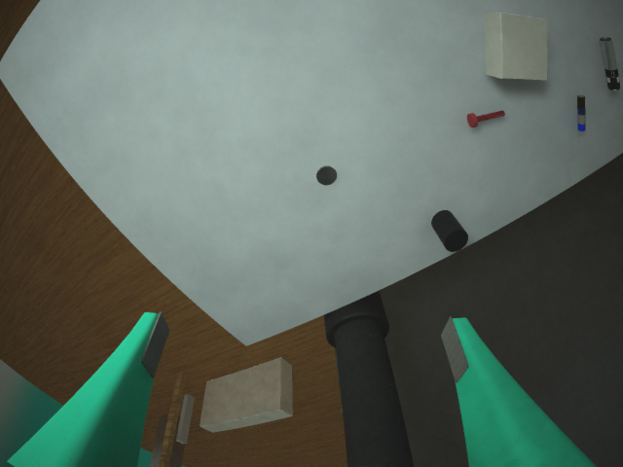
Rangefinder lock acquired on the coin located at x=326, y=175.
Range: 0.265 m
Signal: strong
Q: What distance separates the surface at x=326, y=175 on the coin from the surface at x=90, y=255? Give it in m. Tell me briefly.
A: Straight line: 1.474 m.
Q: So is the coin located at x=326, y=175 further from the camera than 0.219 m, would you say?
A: yes
